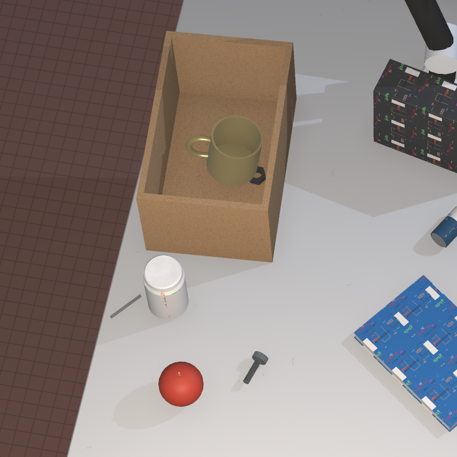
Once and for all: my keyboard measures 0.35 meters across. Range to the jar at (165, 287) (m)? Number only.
3.57
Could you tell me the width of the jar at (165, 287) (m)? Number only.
0.06
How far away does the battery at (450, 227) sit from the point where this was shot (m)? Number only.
3.7
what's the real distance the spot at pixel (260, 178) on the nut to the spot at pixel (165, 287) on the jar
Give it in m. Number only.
0.29
